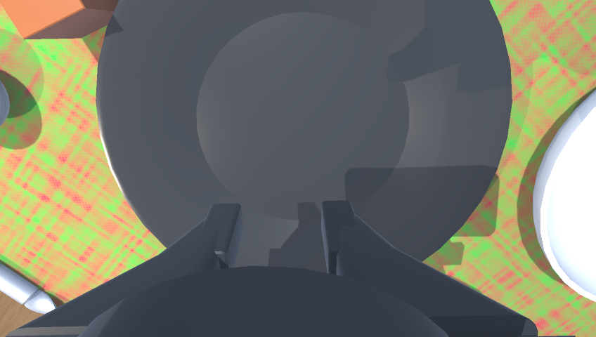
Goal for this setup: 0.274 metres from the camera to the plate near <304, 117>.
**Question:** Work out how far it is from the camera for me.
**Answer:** 0.181 metres

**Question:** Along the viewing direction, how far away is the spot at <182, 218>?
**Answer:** 0.191 metres

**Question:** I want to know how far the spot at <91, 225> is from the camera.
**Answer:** 0.211 metres

